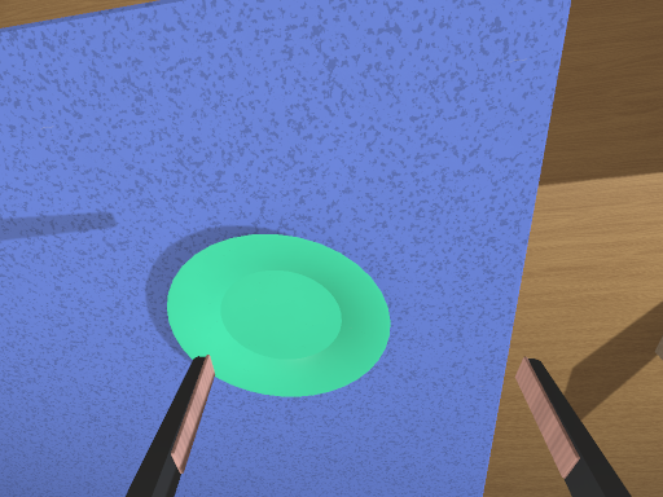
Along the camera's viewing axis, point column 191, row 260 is 254 mm out.
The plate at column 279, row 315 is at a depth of 293 mm.
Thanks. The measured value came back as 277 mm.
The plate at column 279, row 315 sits 277 mm from the camera.
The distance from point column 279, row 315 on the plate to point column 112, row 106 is 169 mm.
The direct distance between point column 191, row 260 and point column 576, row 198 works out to 1293 mm.
